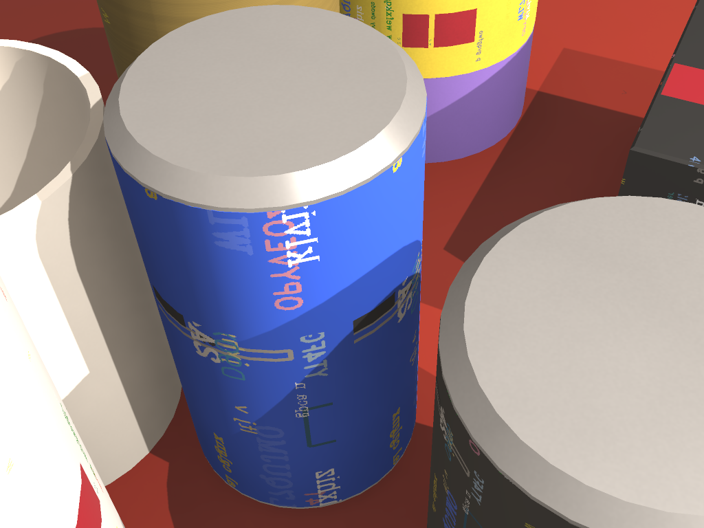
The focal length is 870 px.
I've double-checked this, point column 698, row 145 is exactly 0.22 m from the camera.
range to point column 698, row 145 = 0.22 m
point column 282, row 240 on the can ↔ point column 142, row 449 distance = 0.117 m
